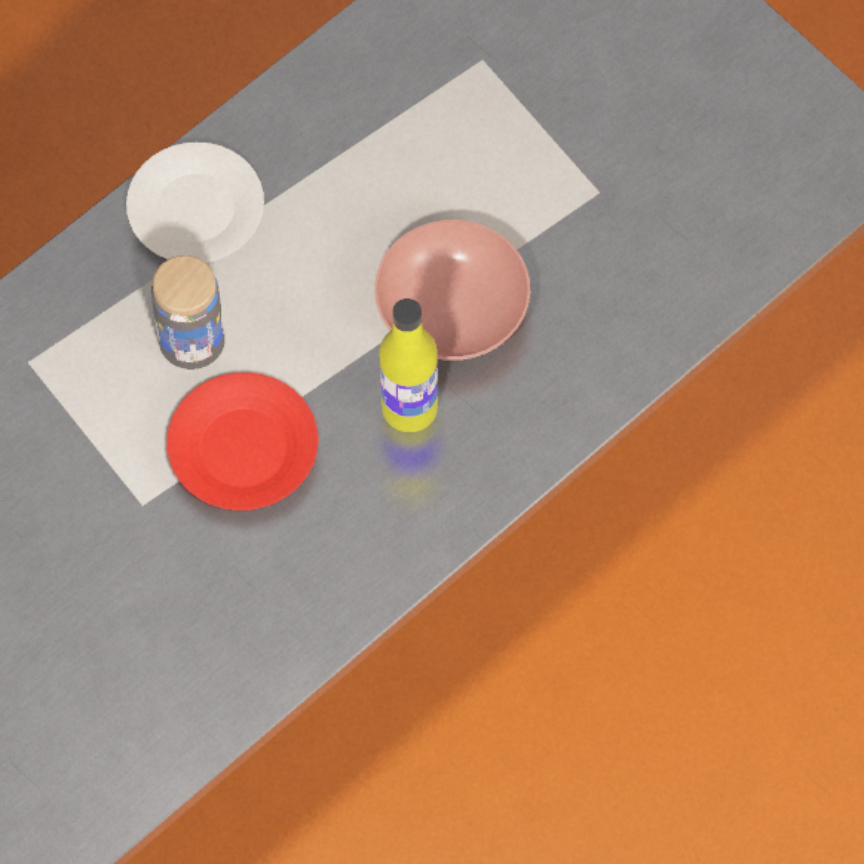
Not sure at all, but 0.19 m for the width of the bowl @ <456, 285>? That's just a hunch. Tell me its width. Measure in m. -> 0.16 m.
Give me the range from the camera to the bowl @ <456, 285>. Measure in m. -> 4.21 m.
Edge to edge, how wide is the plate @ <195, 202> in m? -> 0.15 m.
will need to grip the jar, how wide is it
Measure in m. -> 0.07 m.
